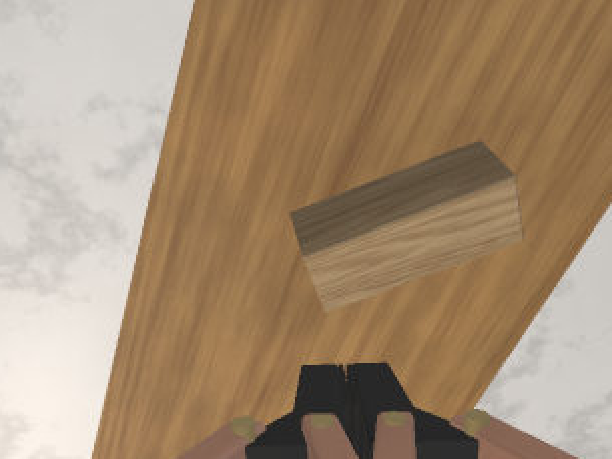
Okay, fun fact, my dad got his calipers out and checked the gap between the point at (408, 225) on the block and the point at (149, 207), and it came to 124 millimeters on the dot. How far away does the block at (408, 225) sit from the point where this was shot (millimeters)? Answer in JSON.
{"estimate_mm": 278}
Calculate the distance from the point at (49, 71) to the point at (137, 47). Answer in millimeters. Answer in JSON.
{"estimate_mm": 38}
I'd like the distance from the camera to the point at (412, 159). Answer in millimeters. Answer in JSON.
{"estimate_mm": 309}
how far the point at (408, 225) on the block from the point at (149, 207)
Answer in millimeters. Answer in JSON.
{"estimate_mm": 124}
